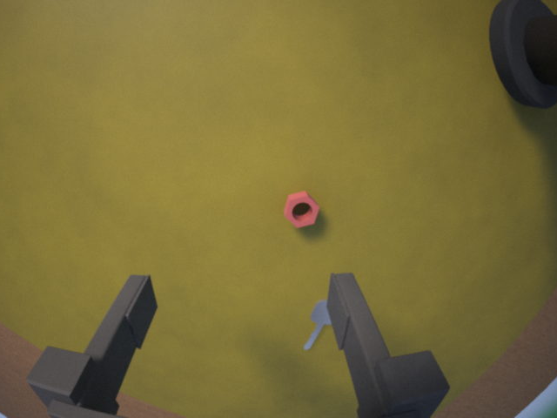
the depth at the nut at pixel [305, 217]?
Close to 0.193 meters.
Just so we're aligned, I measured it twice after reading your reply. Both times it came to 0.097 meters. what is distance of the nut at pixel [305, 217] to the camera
0.097 meters from the camera.
